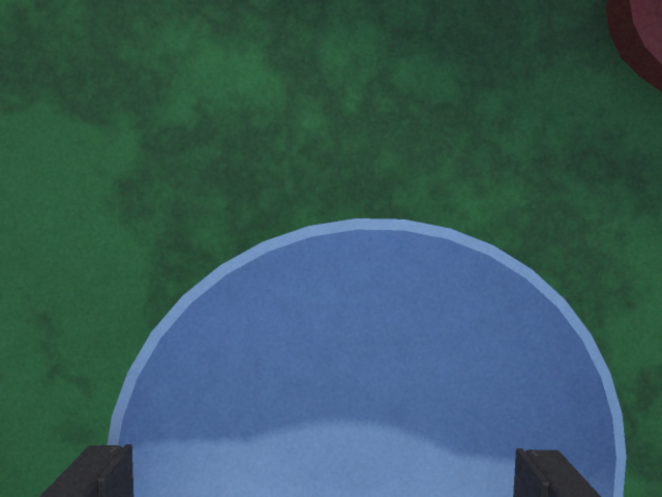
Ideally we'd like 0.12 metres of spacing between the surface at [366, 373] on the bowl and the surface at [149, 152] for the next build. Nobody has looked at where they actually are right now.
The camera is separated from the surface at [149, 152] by 0.17 metres.
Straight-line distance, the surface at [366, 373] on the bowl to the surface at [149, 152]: 0.11 metres.
